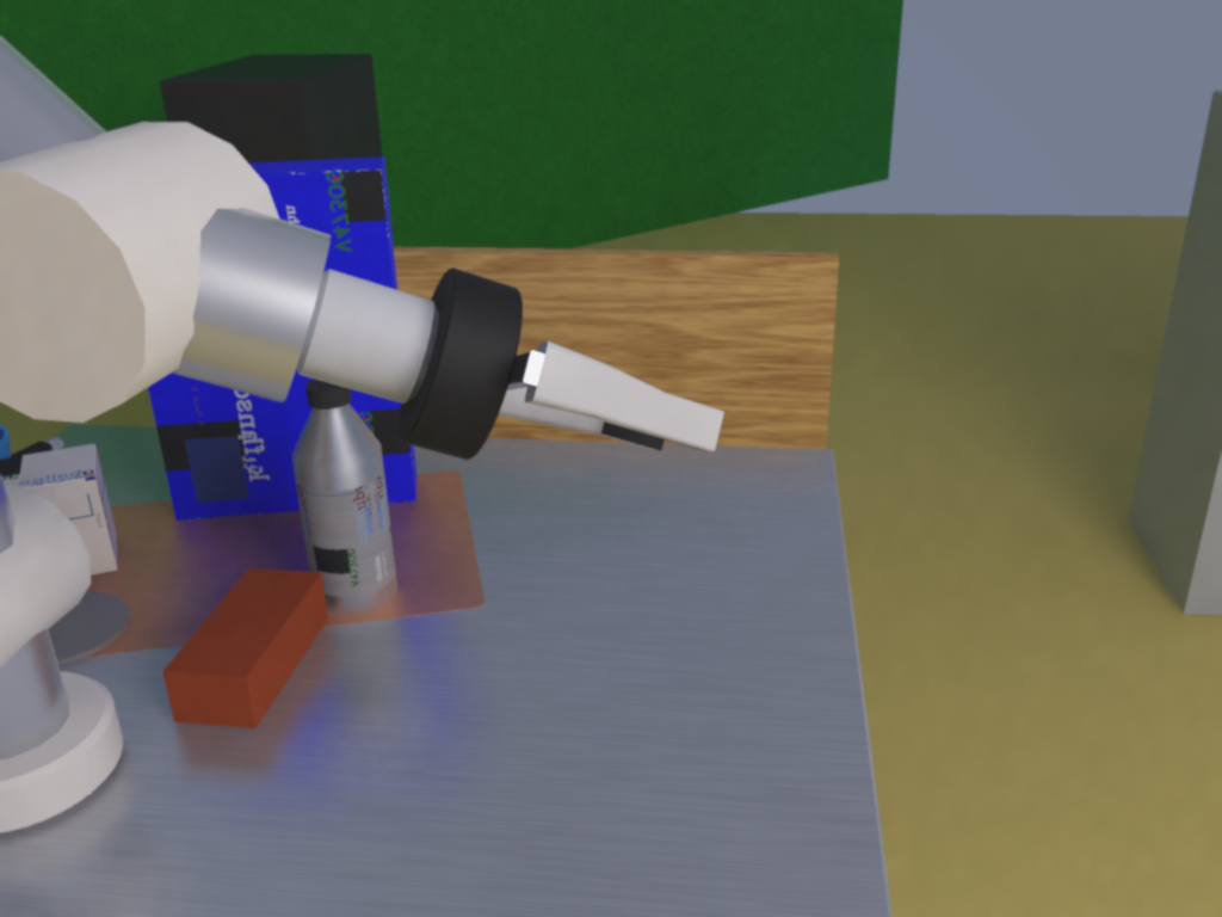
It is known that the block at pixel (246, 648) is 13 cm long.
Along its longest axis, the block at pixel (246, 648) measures 13 cm.
